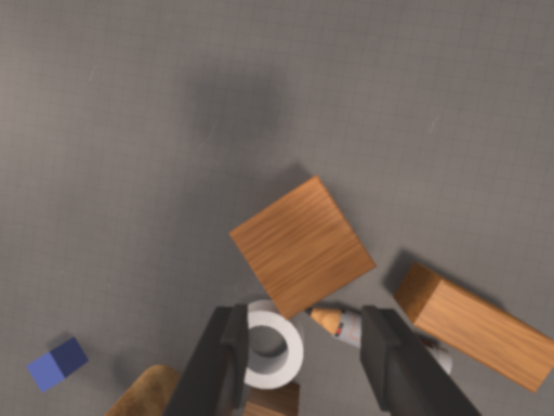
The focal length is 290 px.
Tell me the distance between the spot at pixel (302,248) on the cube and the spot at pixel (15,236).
The Euclidean distance from the spot at pixel (302,248) on the cube to the spot at pixel (15,236) measures 8.9 in.
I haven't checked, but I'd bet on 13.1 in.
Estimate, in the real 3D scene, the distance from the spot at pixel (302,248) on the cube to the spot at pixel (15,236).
Measured in 3D, the distance from the spot at pixel (302,248) on the cube to the spot at pixel (15,236) is 8.9 in.
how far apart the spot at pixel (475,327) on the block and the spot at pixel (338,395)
The 3D distance between the spot at pixel (475,327) on the block and the spot at pixel (338,395) comes to 4.1 in.
